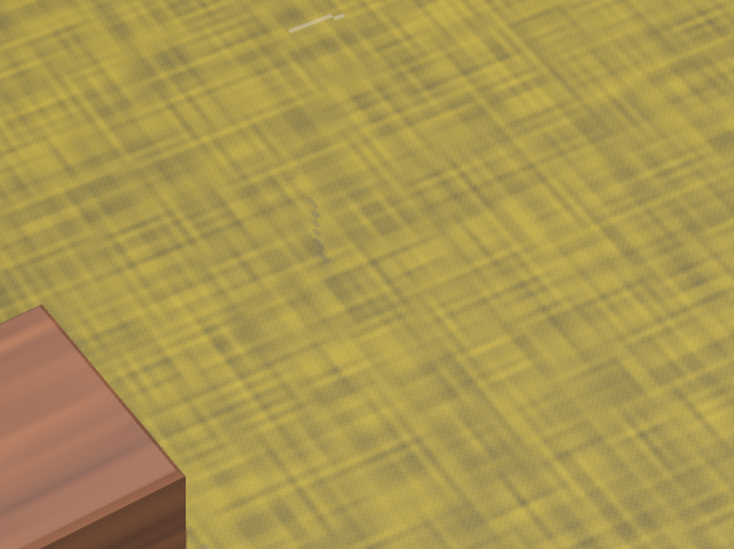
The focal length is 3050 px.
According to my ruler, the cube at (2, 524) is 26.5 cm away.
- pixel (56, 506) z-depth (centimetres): 26.7
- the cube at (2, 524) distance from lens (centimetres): 26.5
